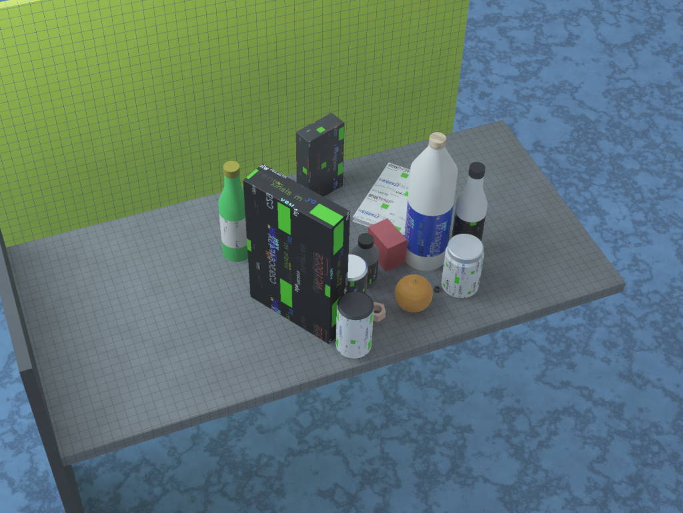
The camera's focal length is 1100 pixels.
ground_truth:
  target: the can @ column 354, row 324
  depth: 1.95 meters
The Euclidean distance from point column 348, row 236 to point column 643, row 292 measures 1.64 meters.
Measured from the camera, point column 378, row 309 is 2.1 meters away.
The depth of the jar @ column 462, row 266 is 2.06 meters.
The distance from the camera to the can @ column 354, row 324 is 1.95 meters.
